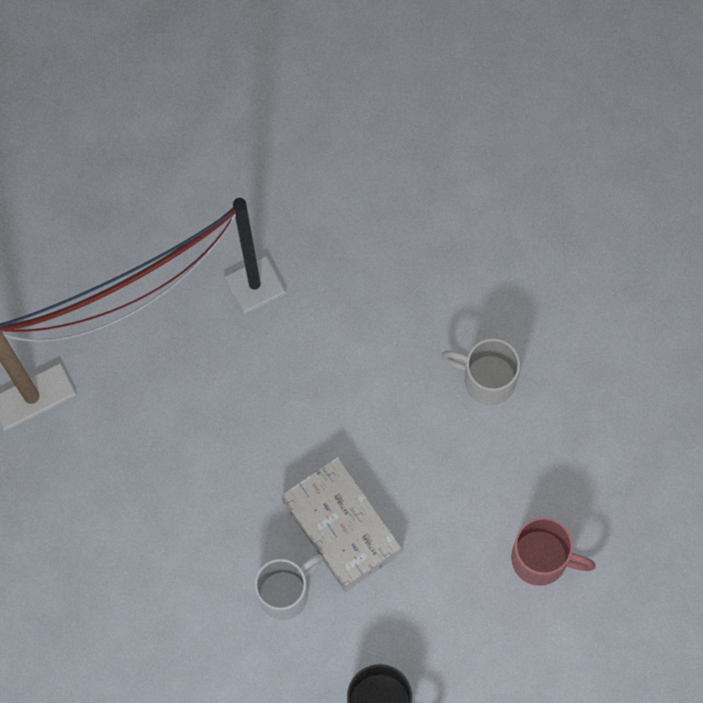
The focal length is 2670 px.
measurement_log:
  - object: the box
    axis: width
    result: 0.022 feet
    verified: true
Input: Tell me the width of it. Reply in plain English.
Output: That 0.022 feet doesn't fit this picture. I'd estimate 0.3 feet.
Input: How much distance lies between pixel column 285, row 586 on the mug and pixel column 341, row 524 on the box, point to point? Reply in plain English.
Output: My estimate is 0.4 feet.
